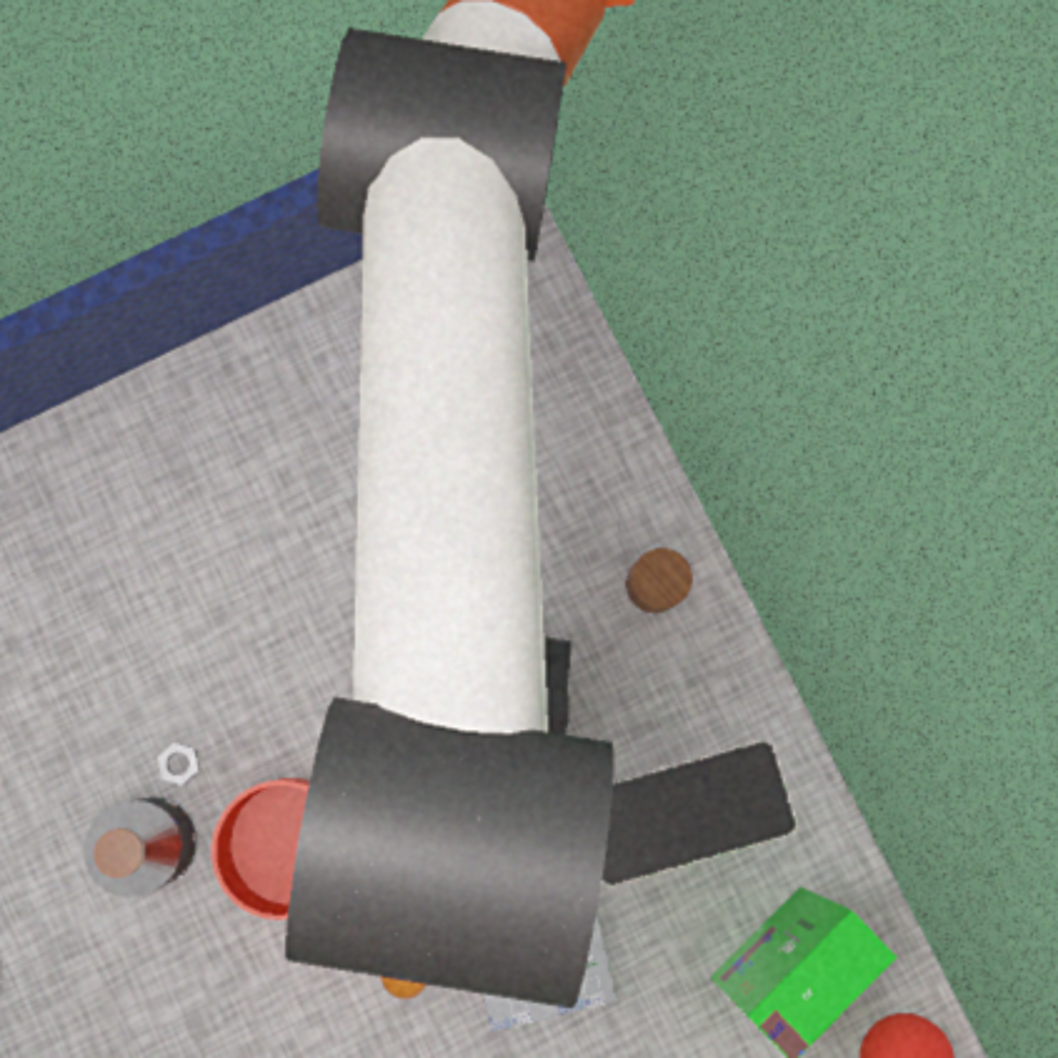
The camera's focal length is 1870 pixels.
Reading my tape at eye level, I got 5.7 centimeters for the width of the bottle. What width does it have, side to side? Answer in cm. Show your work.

True size ~ 5.7 cm, as given
No estimate is needed, so the answer is 5.7 cm.
